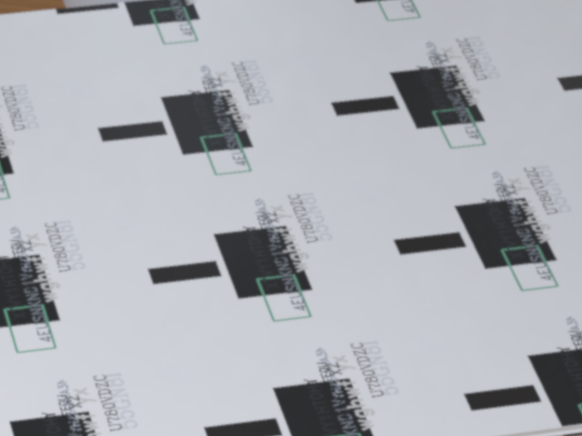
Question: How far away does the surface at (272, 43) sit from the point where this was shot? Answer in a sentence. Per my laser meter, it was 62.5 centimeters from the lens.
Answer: The depth is 62.5 centimeters.

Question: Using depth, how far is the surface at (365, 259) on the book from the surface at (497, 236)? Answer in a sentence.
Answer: It comes to 2.4 centimeters.

